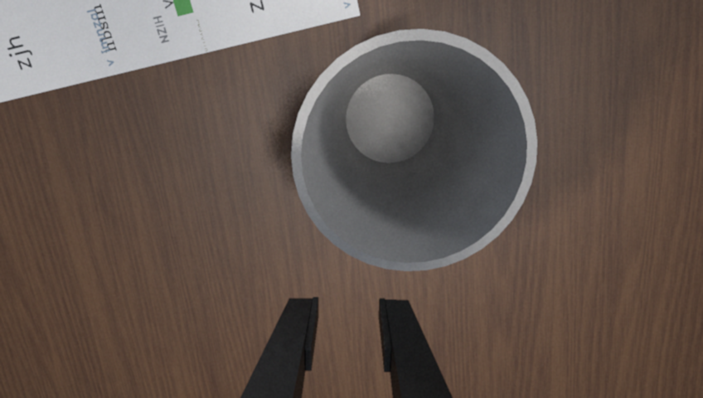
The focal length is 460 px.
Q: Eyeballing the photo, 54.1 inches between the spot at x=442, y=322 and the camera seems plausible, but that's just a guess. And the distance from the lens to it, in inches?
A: 11.1 inches
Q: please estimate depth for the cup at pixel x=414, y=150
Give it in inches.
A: 9.8 inches
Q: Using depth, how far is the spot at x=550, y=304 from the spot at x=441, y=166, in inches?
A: 5.1 inches
